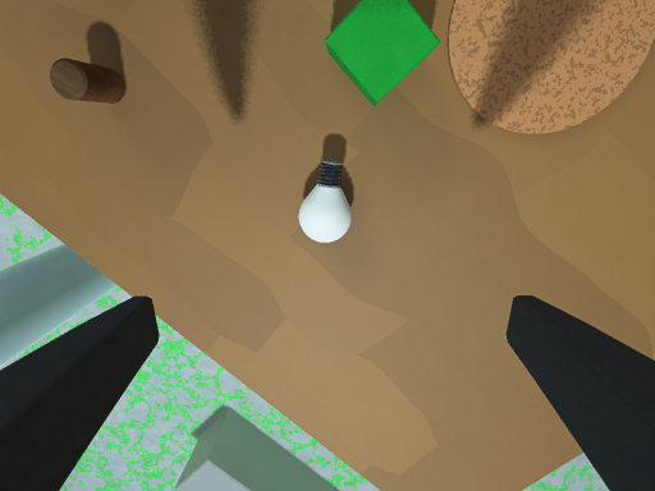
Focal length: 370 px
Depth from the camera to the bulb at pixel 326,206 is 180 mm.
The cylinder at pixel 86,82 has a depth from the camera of 164 mm.
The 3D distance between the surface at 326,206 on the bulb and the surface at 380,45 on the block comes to 72 mm.
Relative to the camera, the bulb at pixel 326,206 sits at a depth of 180 mm.
